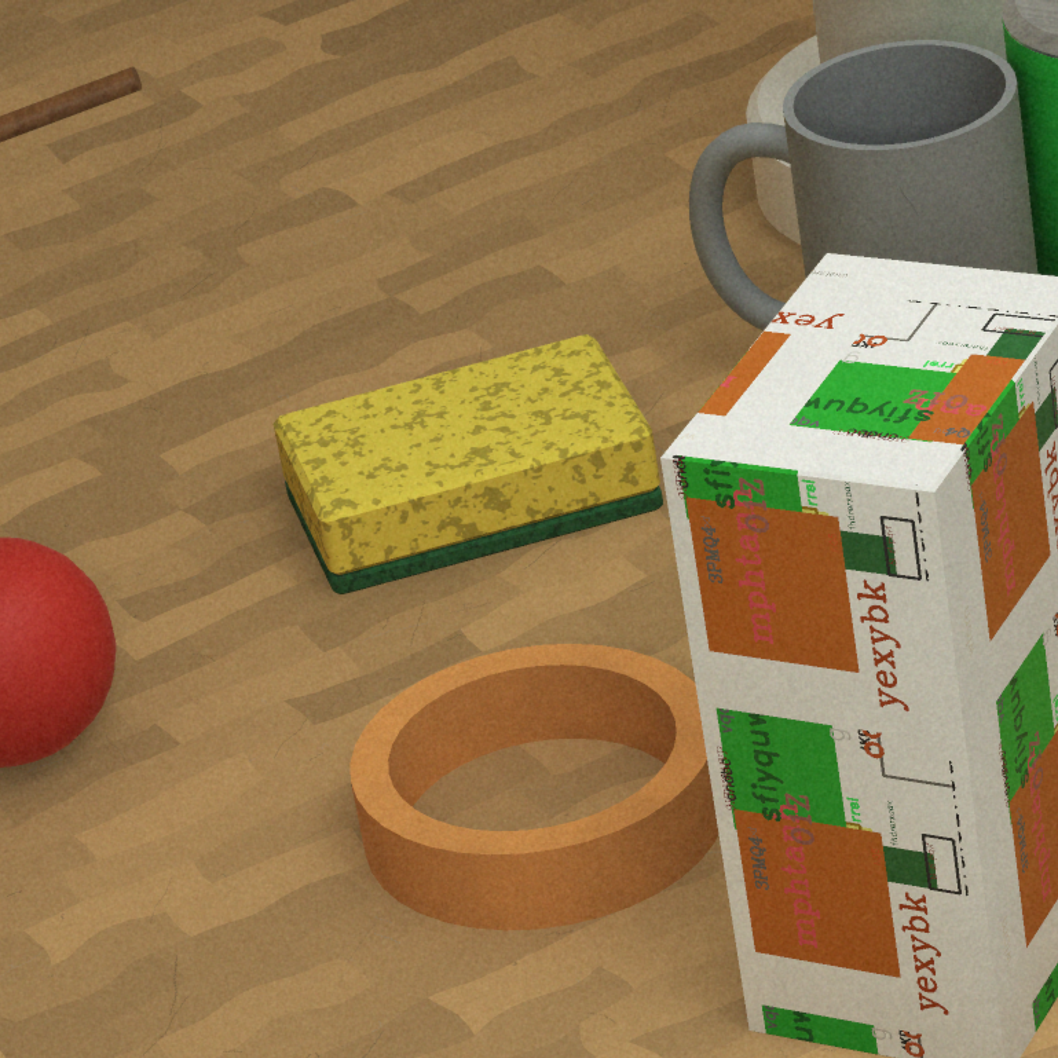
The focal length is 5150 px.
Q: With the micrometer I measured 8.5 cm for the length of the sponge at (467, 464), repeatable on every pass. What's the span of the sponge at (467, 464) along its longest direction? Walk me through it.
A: True size = 8.5 cm (as stated)
So the length is 8.5 cm.
